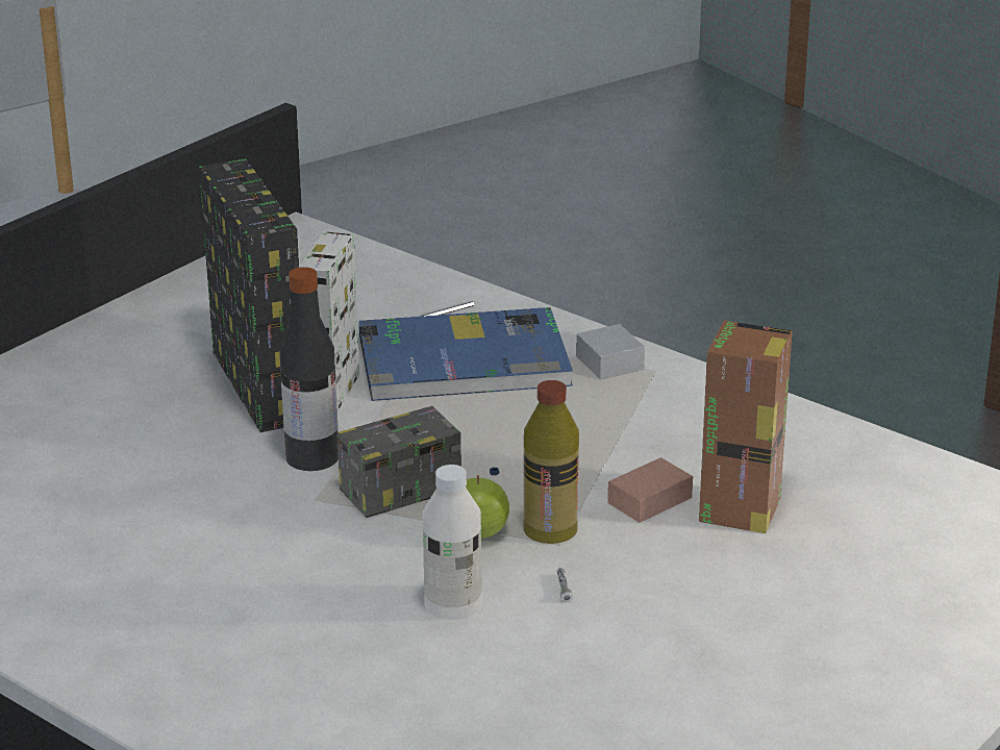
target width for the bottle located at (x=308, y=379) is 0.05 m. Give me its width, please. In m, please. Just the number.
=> 0.06
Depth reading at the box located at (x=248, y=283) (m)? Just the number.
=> 2.43
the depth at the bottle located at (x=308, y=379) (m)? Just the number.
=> 2.39
